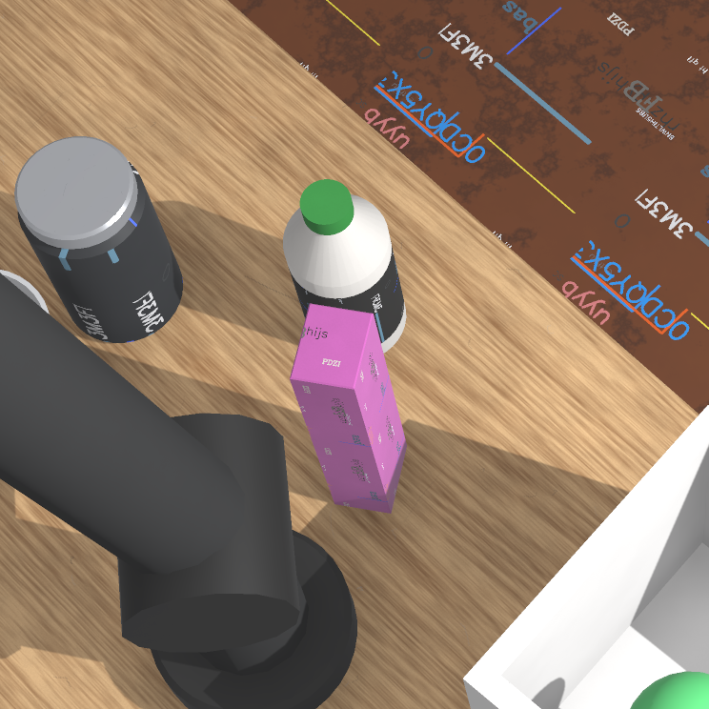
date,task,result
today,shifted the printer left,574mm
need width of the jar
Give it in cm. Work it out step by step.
Distance ≈ 126.1 cm
Edge pixels: (43, 267), (155, 211)
Size in the image = √((155 − 43)² + (267 − 211)²) = 125 px
Focal length ≈ 2110 px
Physical size = distance × size in the image / focal length = 126.1 × 125 / 2110 = 7.5 cm
